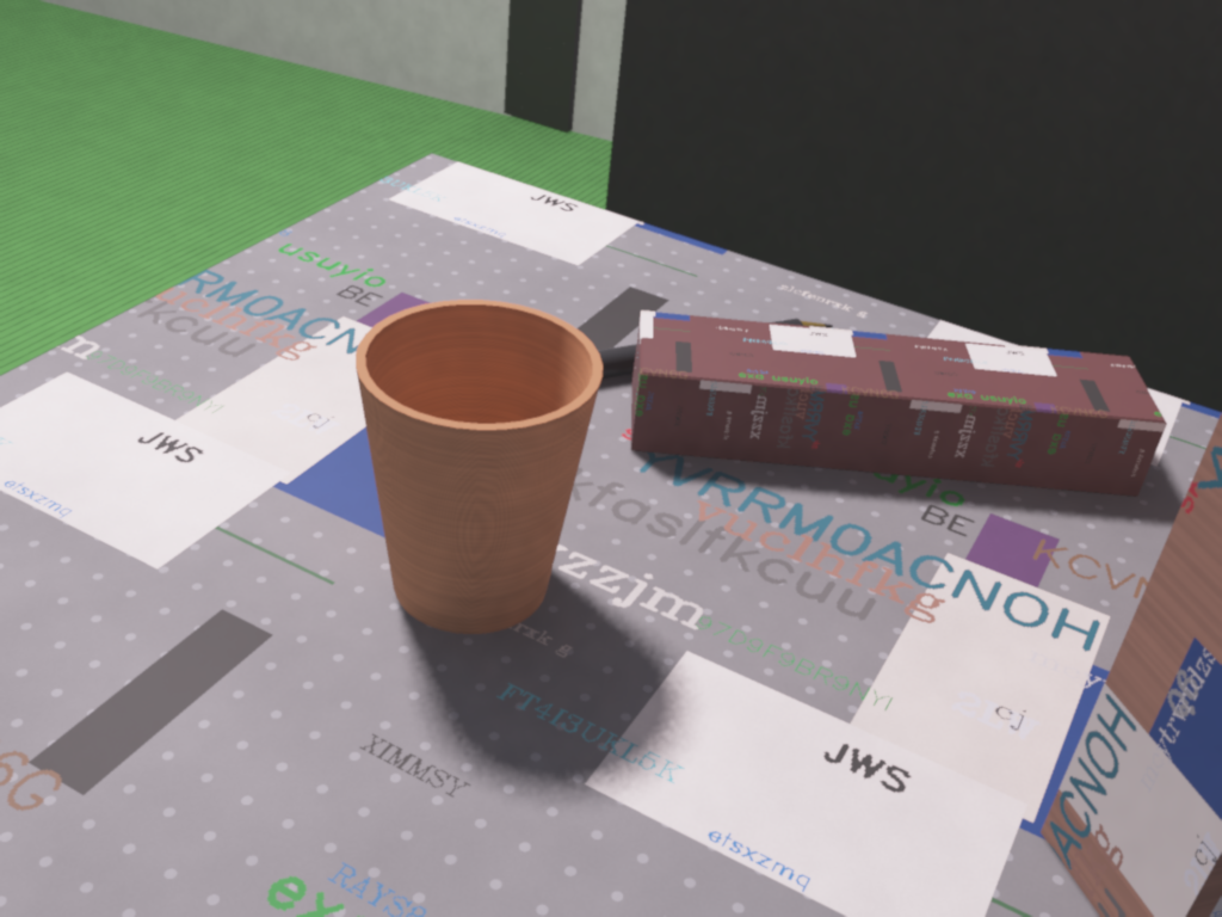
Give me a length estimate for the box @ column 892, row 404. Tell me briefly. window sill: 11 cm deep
It's about 20.7 cm long.
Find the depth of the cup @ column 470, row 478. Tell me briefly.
38.9 cm, roughly.
